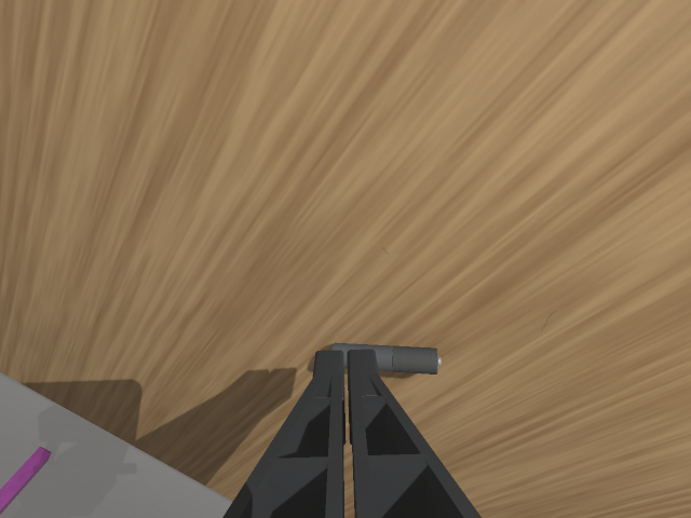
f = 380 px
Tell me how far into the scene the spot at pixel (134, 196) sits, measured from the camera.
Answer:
About 14.7 cm from the camera.
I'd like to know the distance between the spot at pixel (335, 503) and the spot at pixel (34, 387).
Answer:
Around 27.8 cm.
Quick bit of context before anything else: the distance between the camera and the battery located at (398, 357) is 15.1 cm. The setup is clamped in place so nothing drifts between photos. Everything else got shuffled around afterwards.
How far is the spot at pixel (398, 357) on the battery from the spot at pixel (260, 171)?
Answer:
It comes to 8.9 cm.
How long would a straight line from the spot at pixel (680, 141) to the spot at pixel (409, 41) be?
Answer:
Straight line: 7.6 cm.
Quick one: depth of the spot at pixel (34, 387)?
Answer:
It's 24.8 cm away.
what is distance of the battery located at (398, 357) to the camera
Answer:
The depth is 15.1 cm.
